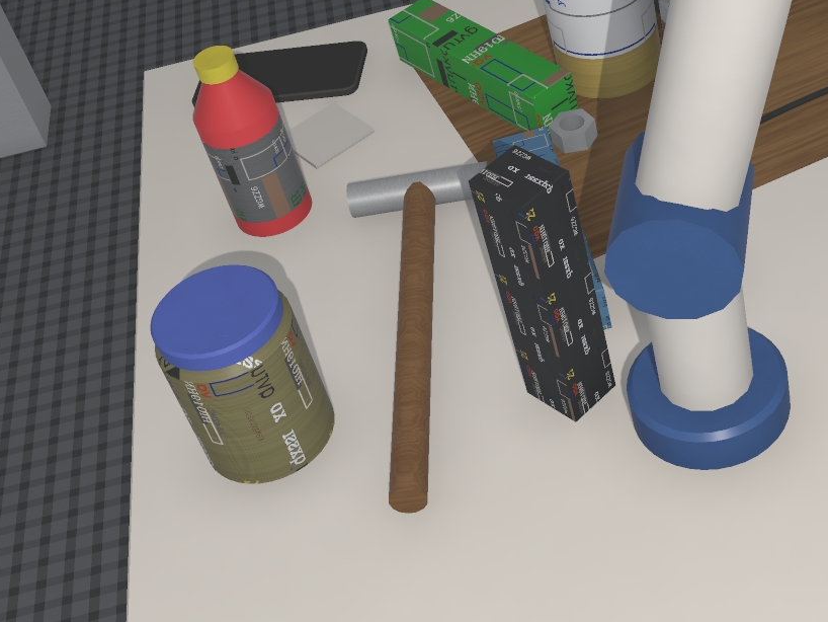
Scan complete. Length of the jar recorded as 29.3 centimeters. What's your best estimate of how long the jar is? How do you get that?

True span = 29.3 cm (your figure)
No estimate is needed, so the answer is 29.3 cm.
